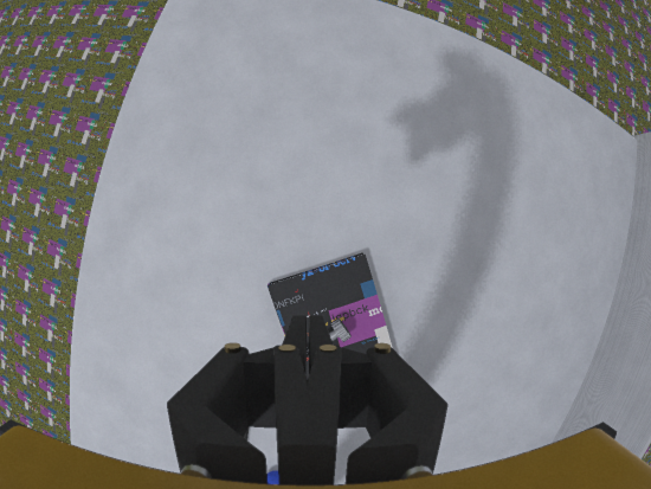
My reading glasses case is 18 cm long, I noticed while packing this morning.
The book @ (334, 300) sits 41.7 cm from the camera.
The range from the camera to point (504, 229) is 44.3 cm.
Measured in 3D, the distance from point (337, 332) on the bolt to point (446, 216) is 21 cm.
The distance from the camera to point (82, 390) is 42.3 cm.
